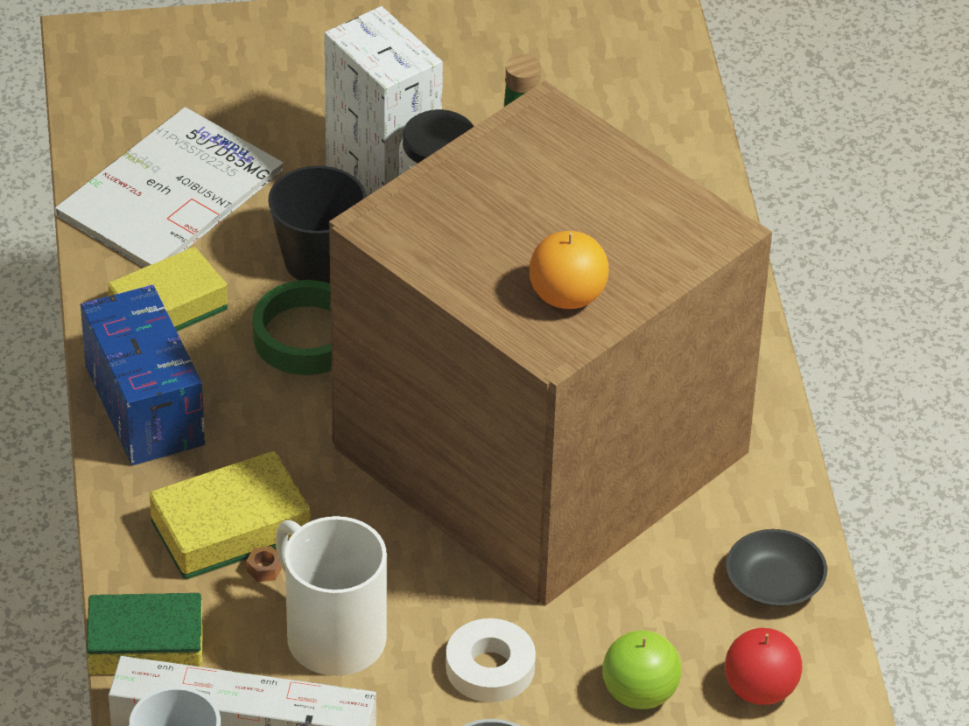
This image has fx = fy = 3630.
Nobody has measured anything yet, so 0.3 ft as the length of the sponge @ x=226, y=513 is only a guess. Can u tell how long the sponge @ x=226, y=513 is roughly 0.4 ft
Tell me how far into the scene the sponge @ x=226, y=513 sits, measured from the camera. roughly 9.8 ft
